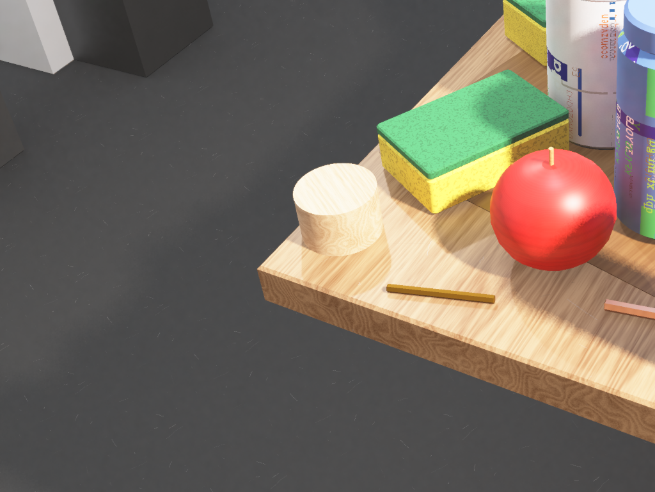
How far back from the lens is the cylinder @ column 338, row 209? roughly 0.607 m
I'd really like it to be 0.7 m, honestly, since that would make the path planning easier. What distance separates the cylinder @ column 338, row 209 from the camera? roughly 0.607 m
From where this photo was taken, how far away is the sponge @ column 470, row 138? roughly 0.636 m
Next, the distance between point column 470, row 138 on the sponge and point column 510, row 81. roughly 0.066 m
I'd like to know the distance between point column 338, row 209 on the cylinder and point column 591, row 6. roughly 0.184 m
